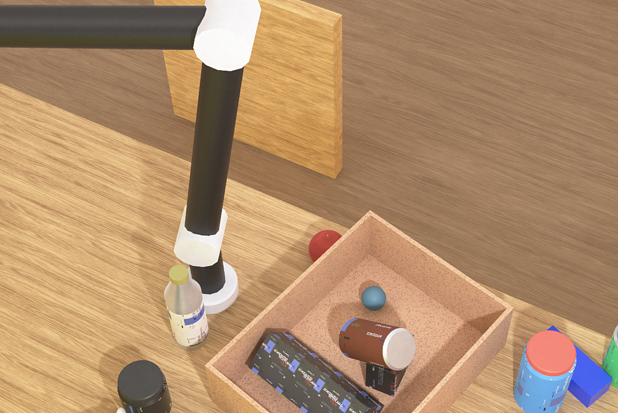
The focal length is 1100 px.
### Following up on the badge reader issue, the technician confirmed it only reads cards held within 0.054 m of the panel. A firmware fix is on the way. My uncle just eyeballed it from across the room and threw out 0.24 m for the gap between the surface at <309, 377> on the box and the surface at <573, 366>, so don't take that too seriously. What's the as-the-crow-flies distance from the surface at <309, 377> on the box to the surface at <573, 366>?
0.41 m.

